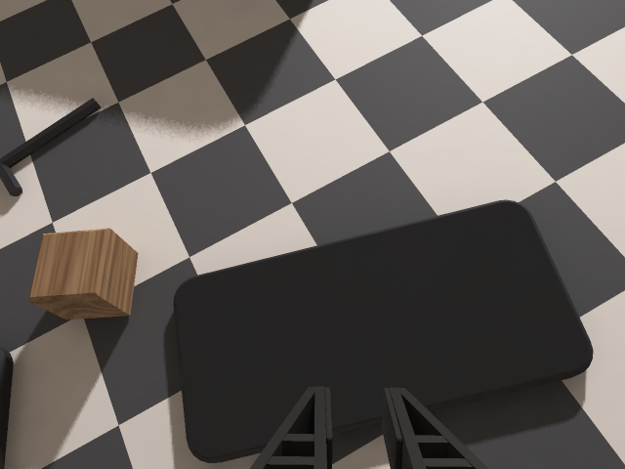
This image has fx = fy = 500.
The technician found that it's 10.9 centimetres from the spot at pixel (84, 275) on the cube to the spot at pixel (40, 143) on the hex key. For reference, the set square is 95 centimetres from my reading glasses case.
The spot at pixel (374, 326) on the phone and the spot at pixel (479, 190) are 8.4 centimetres apart.
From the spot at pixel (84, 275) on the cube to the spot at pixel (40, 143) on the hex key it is 10.9 centimetres.
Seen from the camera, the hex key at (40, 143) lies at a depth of 27.4 centimetres.
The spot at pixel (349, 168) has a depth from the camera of 24.8 centimetres.
